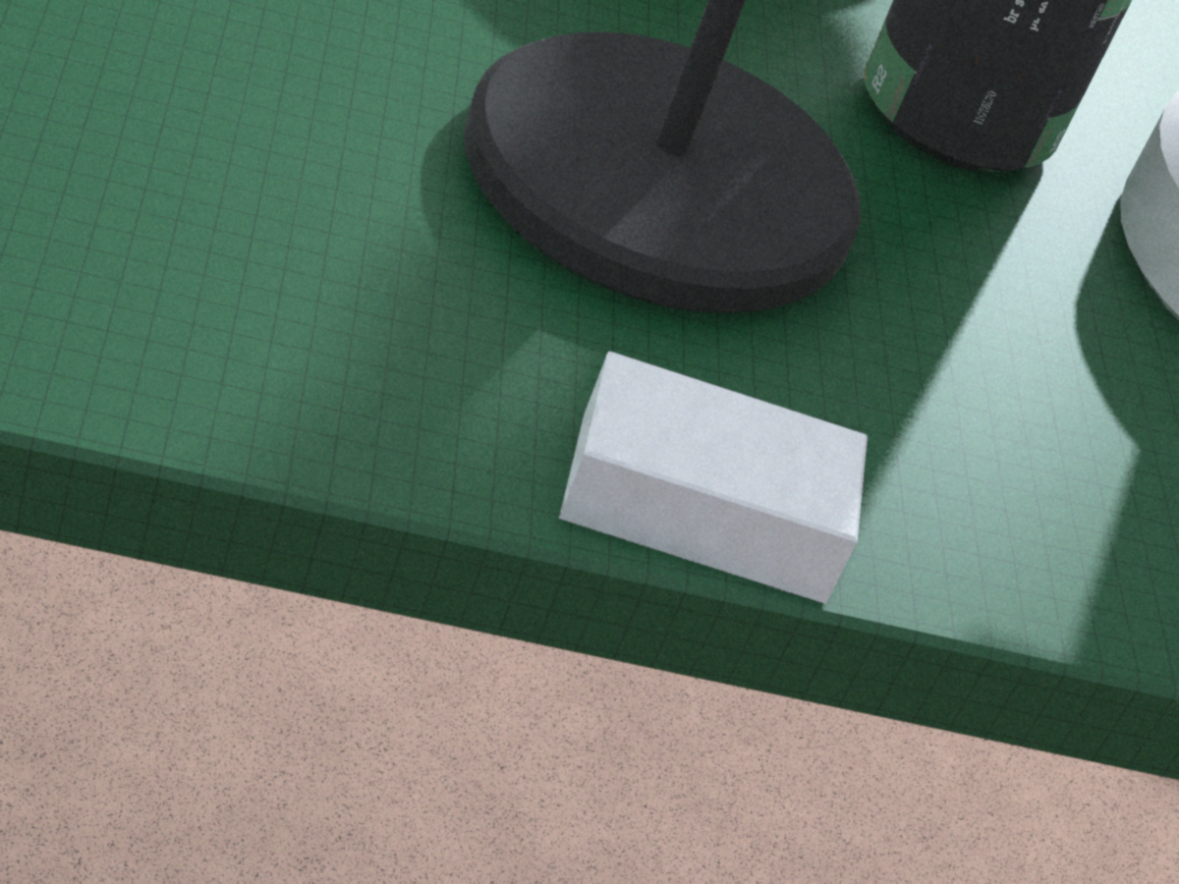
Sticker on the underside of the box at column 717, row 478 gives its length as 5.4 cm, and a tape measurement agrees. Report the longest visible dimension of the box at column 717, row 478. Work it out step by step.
Real size ≈ 5.4 cm, as given
So the length is 5.4 cm.
